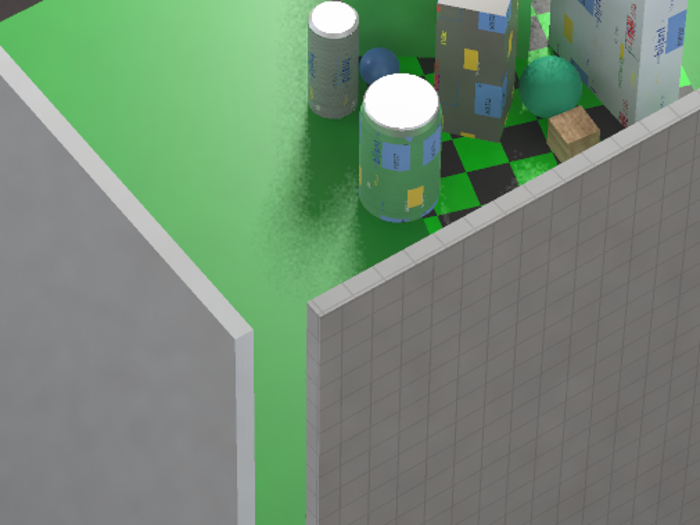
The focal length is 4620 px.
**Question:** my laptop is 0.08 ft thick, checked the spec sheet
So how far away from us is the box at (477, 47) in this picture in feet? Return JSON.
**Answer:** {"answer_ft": 15.6}

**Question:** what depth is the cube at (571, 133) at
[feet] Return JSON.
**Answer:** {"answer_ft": 15.8}

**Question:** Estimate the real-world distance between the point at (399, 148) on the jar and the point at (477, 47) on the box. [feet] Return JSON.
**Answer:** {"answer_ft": 0.5}

